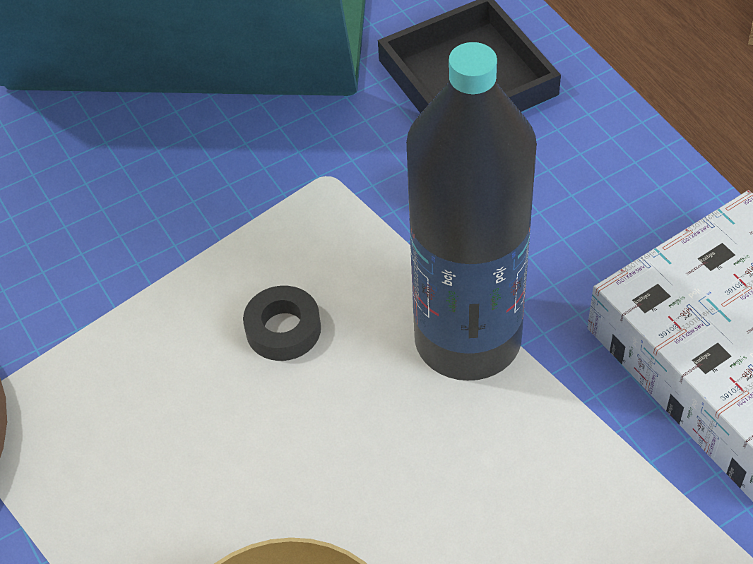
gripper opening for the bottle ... 8 cm
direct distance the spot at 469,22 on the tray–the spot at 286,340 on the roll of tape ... 41 cm
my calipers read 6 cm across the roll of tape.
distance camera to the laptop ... 115 cm
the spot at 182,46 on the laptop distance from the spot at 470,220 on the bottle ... 39 cm
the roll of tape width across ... 6 cm
